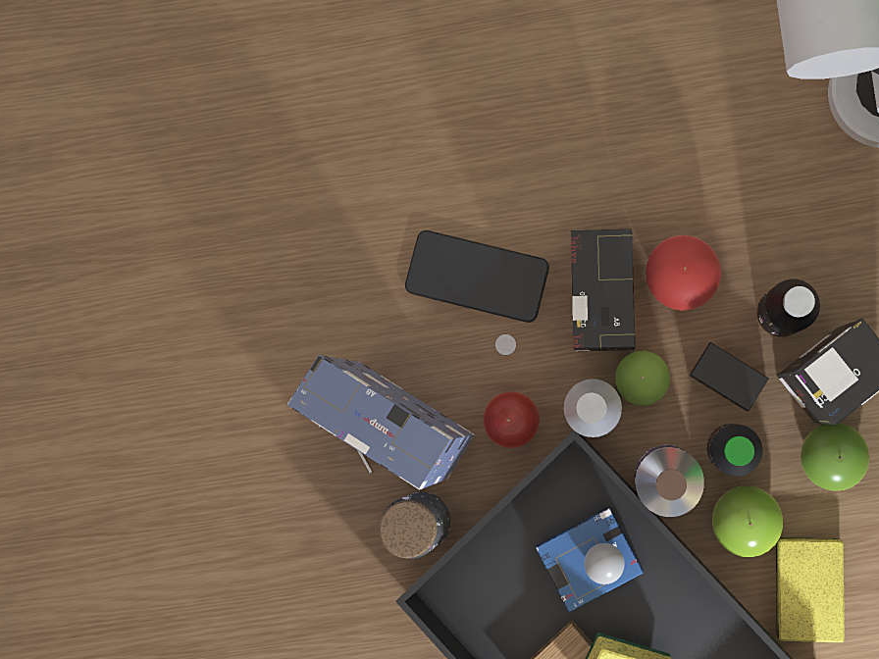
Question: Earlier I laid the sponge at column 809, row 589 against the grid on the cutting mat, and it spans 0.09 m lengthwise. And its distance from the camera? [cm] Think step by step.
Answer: Actual size ≈ 9.0 cm, as given
Edges: (810, 538), (810, 640)
Apparent size = 640 − 538 = 102 px
Focal length ≈ 1360 px
Depth = focal length × actual size ÷ apparent size = 1360 × 9.0 ÷ 102 = 120.0 cm
